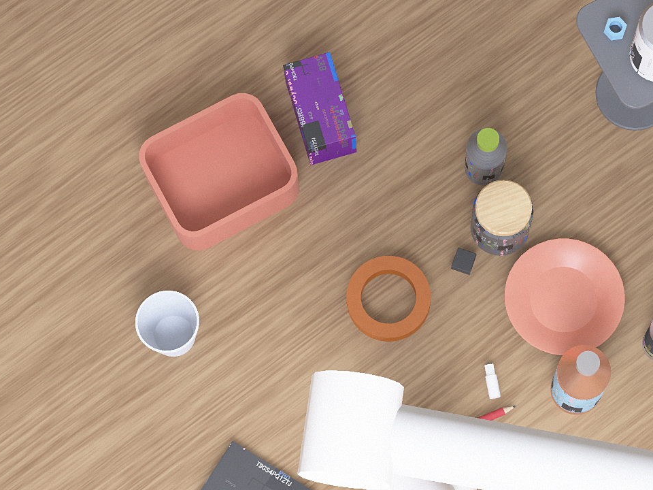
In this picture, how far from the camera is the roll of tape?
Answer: Measured from the camera, the roll of tape is 2.76 metres away.
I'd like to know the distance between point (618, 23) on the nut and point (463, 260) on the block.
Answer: A straight line from point (618, 23) on the nut to point (463, 260) on the block would be 0.4 metres long.
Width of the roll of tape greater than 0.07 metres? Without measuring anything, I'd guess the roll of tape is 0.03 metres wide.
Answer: Yes
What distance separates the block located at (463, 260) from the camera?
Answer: Along the camera's viewing axis, the block located at (463, 260) is 2.78 metres out.
